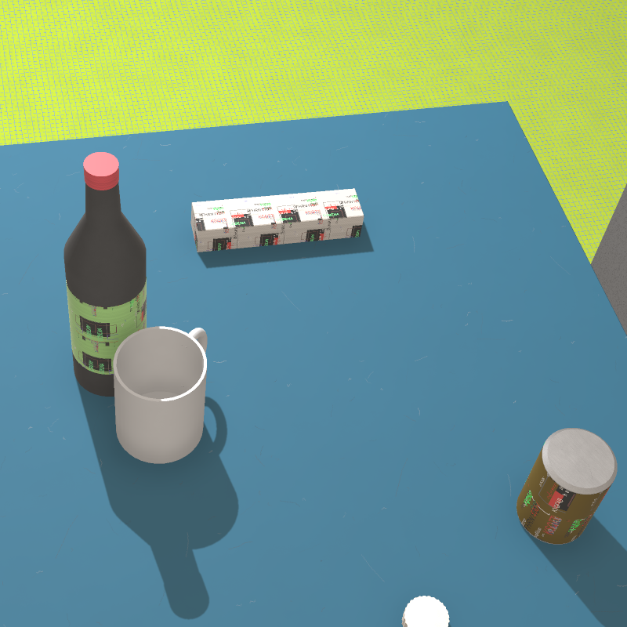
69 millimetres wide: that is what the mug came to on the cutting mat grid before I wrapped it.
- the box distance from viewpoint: 1102 millimetres
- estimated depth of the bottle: 872 millimetres
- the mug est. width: 69 millimetres
